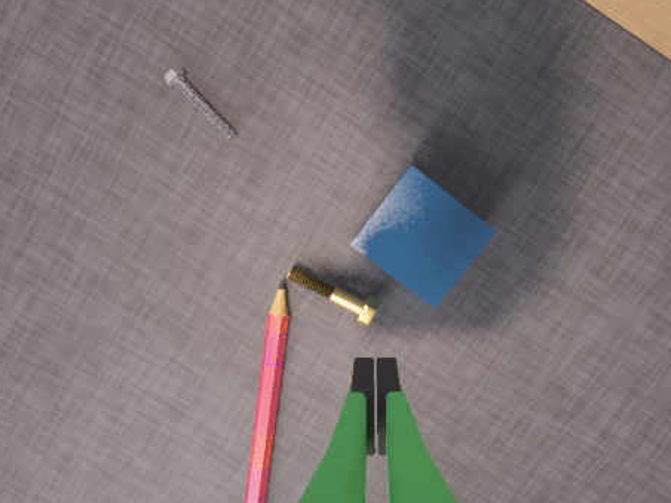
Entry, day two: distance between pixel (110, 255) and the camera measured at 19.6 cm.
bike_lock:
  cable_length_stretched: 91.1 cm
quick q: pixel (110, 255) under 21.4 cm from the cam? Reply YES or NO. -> YES
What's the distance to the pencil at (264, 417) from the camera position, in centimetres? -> That's 19 cm.
